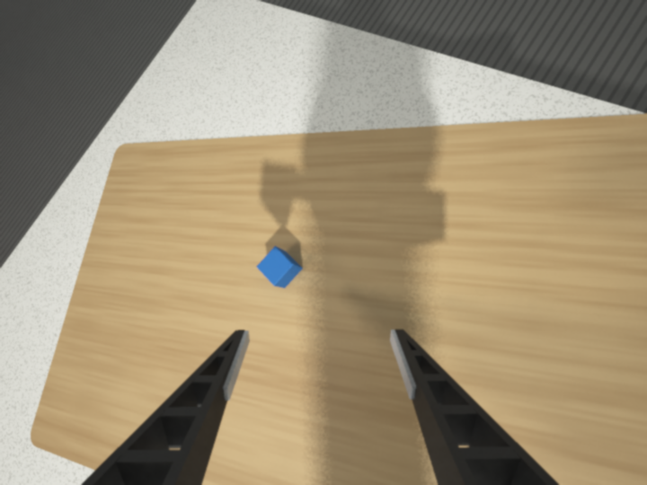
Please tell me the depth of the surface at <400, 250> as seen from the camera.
18.8 centimetres
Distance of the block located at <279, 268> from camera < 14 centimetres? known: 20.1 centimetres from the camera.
No
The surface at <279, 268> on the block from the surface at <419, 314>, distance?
10.1 centimetres
